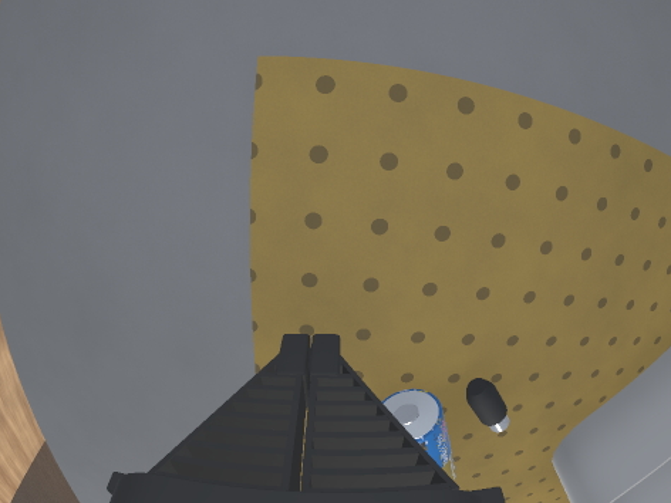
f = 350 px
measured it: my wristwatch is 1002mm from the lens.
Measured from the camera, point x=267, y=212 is 127mm away.
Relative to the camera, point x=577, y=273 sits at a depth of 136mm.
